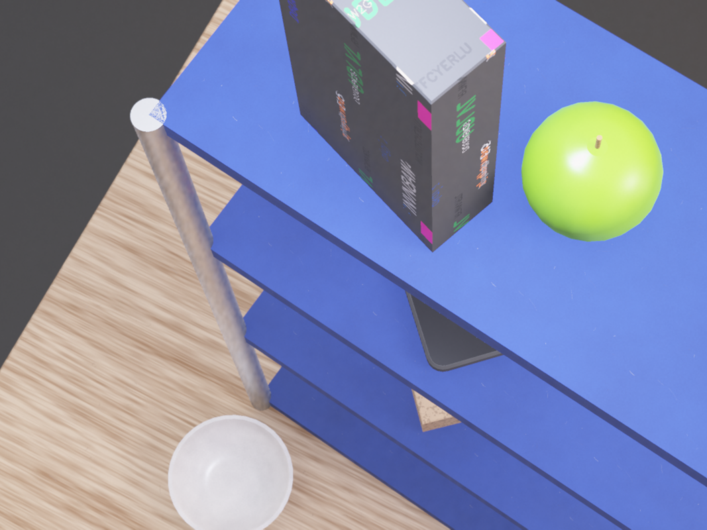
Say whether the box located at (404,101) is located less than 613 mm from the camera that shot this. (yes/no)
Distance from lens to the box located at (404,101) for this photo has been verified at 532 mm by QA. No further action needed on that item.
yes
